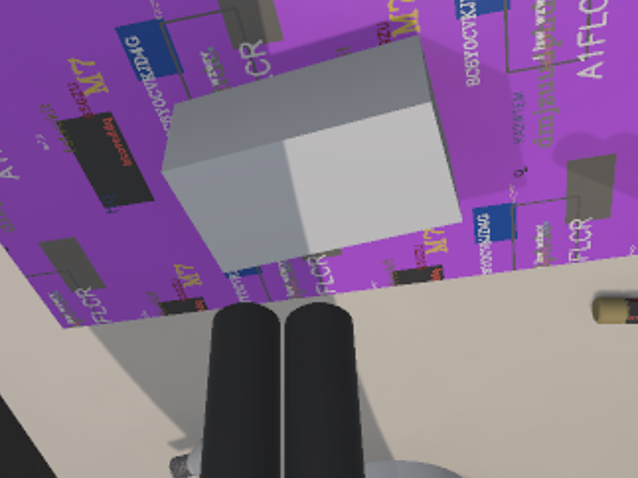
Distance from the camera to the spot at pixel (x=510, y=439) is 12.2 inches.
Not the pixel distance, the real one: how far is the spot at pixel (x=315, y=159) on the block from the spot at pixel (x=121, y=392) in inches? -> 6.7
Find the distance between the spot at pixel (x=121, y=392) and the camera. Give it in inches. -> 11.2
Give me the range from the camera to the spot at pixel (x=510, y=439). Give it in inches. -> 12.2
